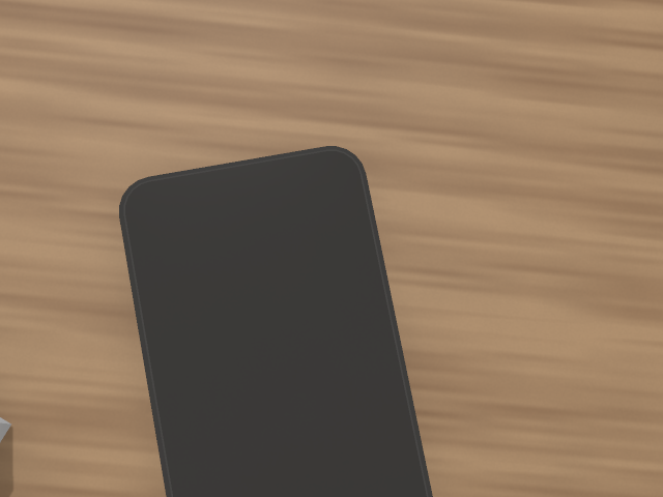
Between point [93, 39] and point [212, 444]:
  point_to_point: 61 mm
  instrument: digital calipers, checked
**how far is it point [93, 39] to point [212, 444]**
61 mm.

